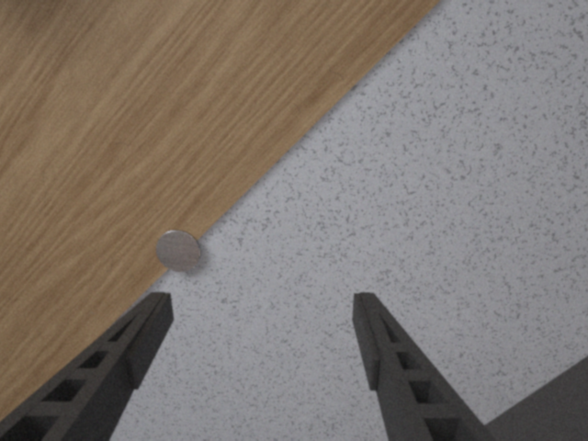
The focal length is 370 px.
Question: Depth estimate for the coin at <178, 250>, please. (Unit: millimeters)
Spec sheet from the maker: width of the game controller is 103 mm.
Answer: 192 mm

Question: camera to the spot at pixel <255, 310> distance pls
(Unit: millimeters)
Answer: 206 mm

